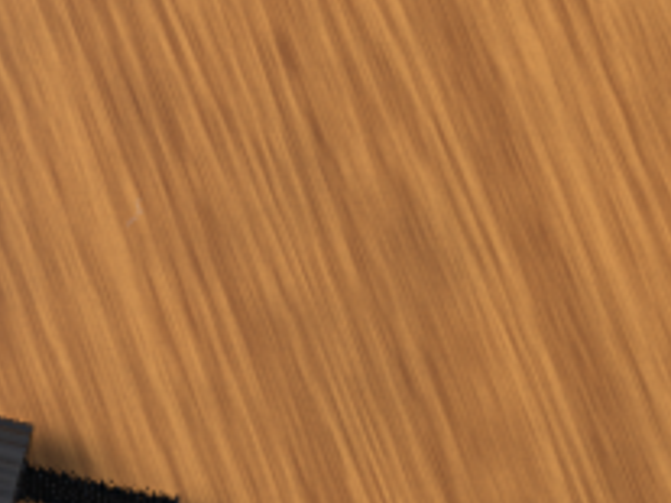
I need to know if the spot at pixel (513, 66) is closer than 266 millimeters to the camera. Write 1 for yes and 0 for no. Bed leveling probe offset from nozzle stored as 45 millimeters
1
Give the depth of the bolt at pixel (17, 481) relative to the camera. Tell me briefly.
Estimated at 166 millimeters.
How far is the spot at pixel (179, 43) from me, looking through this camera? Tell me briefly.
About 190 millimeters.
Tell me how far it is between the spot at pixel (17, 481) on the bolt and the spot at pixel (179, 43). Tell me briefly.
approx 64 millimeters
